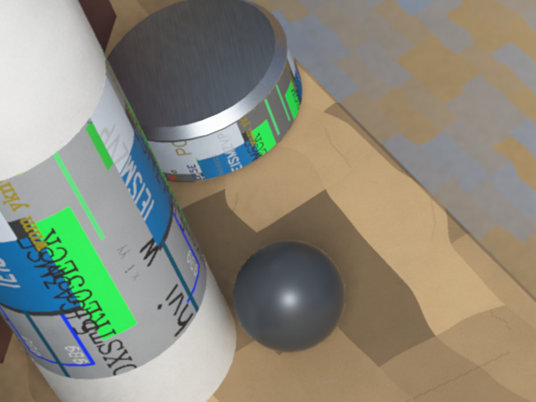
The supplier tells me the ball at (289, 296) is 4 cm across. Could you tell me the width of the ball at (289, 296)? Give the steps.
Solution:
Actual size = 4.0 cm (from the question)
So the width is 4.0 cm.
